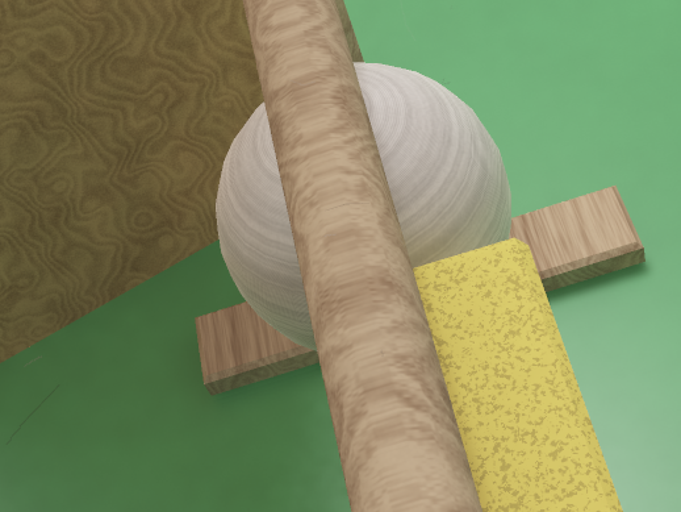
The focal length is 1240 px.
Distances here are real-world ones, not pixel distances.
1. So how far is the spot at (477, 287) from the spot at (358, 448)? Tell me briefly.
Close to 0.055 m.
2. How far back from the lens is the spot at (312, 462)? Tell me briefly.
Roughly 0.42 m.
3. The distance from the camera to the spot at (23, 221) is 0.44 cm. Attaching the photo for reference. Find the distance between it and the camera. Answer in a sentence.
It looks closer to 0.441 m, so I'd double-check that 0.44 cm.
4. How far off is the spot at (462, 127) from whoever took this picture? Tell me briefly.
0.263 m.
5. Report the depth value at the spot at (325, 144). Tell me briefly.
Close to 0.217 m.
